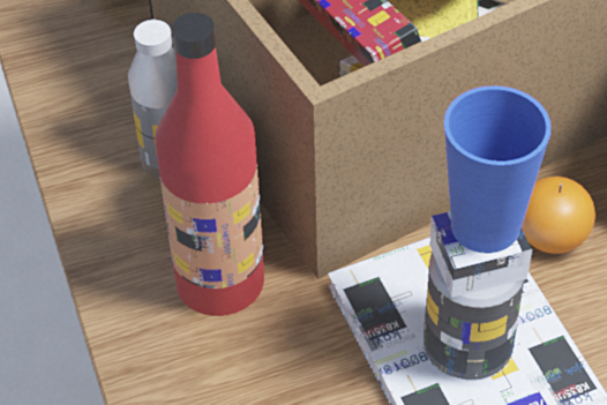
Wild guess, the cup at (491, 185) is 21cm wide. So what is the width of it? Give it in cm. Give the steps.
Distance ≈ 99.8 cm
Opposite edges: (448, 170), (538, 170)
Apparent size = 538 − 448 = 90 px
Focal length ≈ 1450 px
Actual size = distance × apparent size ÷ focal length = 99.8 × 90 ÷ 1450 = 6.2 cm
